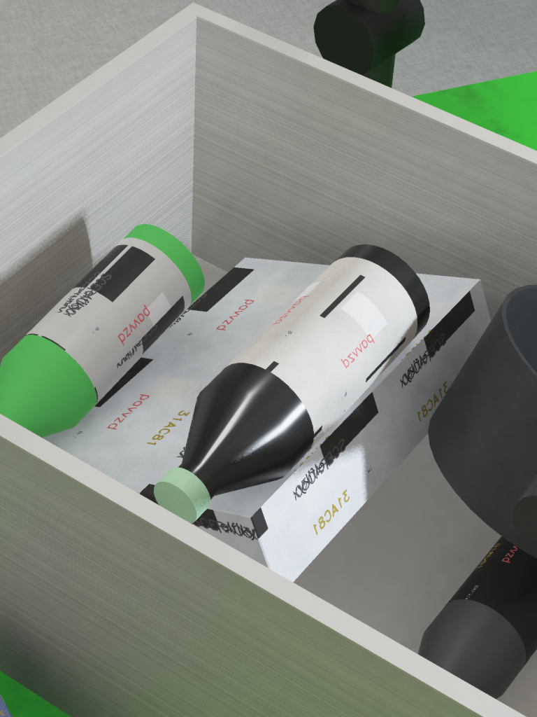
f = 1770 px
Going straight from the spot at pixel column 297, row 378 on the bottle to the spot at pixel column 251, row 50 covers 0.307 metres.
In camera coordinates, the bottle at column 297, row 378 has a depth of 1.011 metres.
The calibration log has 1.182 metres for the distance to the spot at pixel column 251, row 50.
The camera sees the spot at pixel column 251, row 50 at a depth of 1.182 metres.
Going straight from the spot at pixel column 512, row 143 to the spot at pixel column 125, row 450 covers 0.308 metres.
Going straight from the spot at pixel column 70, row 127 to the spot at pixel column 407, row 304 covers 0.252 metres.
